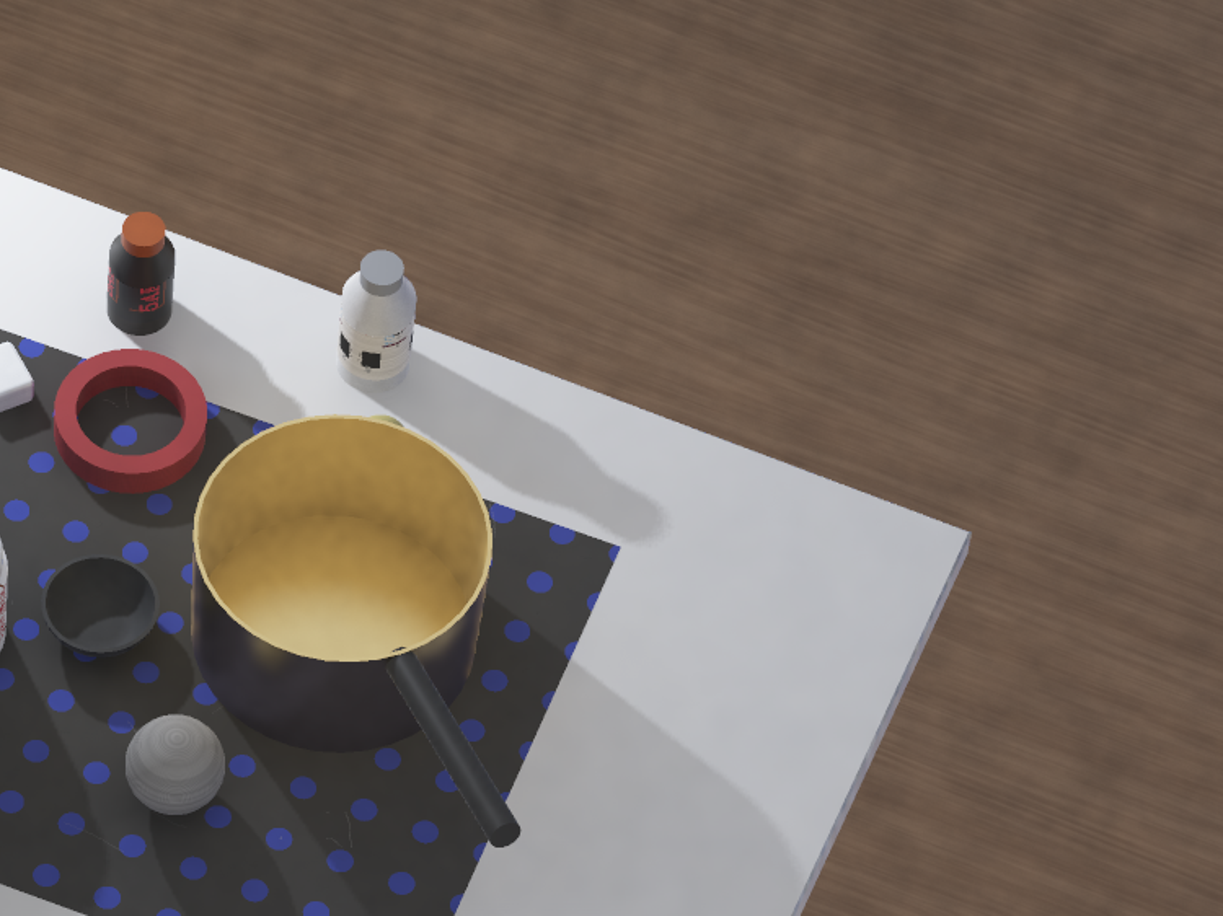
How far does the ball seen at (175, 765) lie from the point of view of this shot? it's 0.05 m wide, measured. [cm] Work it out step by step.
Actual span = 5.0 cm (your figure)
Edge pixels: (126, 764), (224, 764)
Span in the image = 224 - 126 = 98 px
Focal length ≈ 7700 px
Depth = focal length × actual span / span in the image = 7700 × 5.0 / 98 = 392.9 cm
